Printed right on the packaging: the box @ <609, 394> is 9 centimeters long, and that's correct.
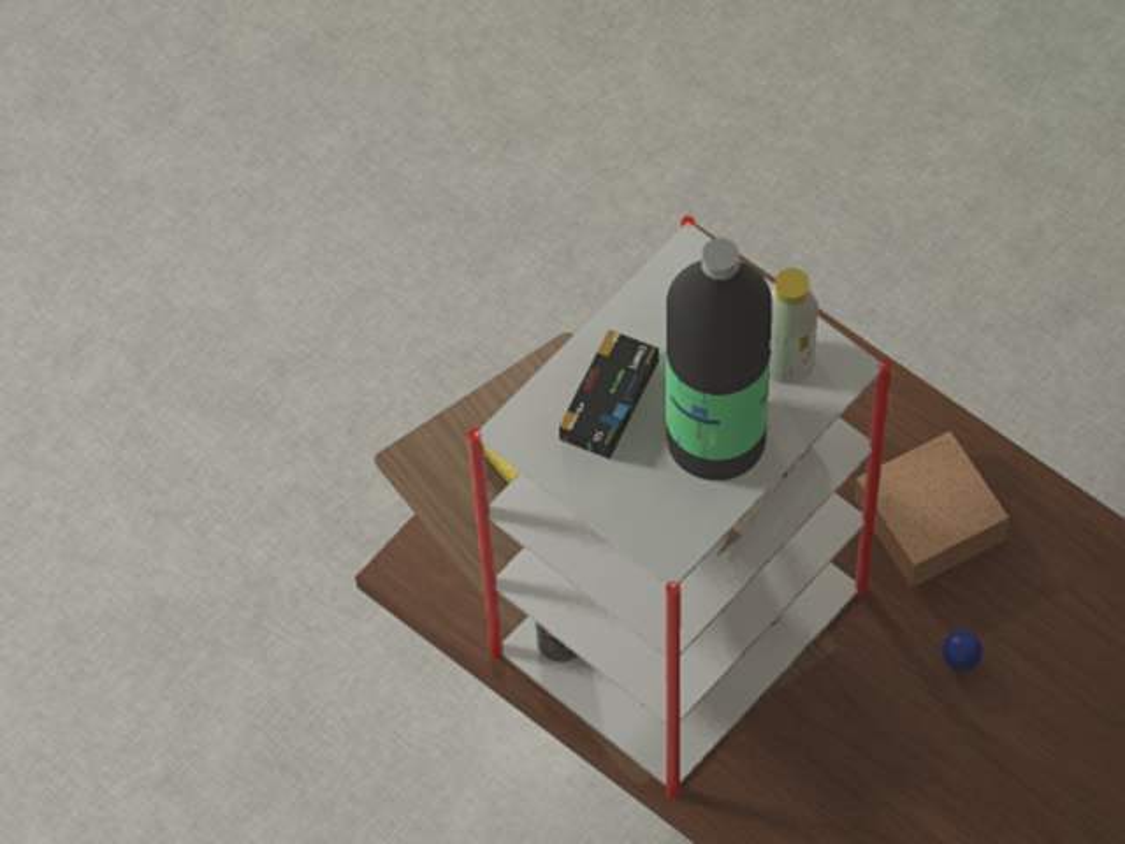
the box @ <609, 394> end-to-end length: 9 centimeters
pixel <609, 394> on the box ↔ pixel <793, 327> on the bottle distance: 14 centimeters
